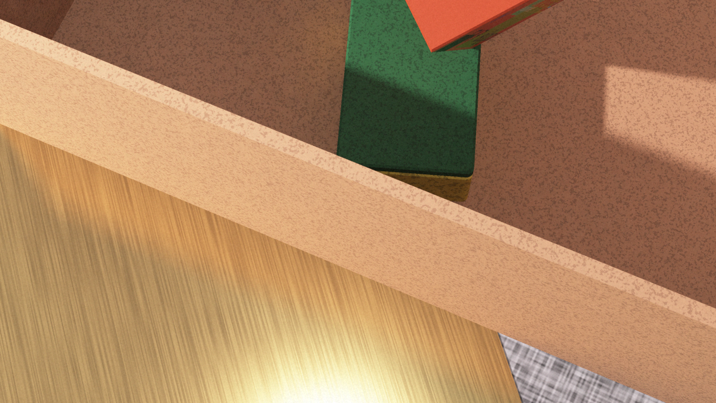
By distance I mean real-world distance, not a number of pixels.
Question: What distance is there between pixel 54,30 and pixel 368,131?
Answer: Roughly 0.165 m.

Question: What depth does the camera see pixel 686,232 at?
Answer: Roughly 0.512 m.

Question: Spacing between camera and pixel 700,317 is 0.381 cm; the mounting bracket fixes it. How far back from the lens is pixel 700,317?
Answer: Roughly 0.381 m. The 0.381 cm figure must have the wrong number or unit.

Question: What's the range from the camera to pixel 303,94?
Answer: Roughly 0.536 m.

